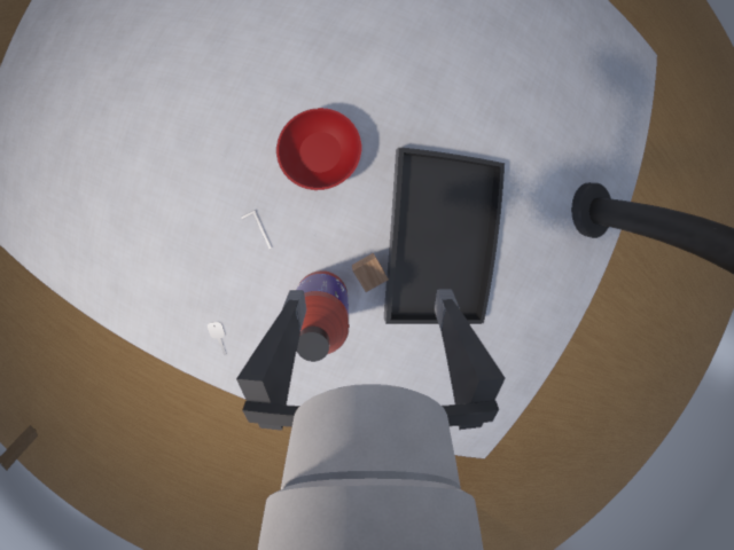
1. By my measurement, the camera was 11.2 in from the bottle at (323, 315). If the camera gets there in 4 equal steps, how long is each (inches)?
2.8 in
